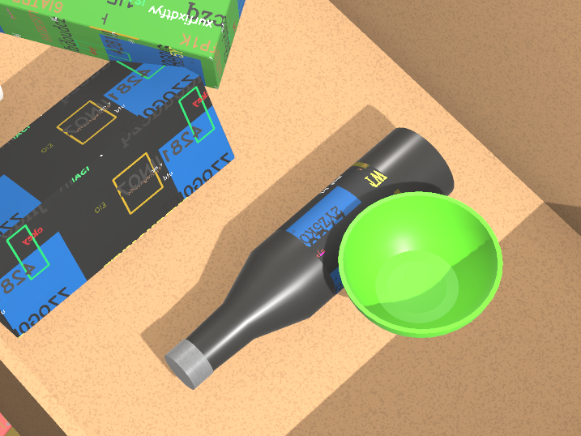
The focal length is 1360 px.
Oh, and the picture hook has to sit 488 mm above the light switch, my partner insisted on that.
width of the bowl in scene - 101 mm
